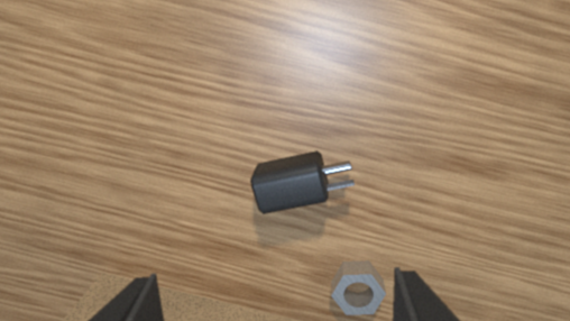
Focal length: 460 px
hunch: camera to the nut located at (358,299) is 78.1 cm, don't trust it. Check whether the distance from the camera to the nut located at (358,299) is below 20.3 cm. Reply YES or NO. NO
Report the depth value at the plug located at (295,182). It's 27.1 cm away.
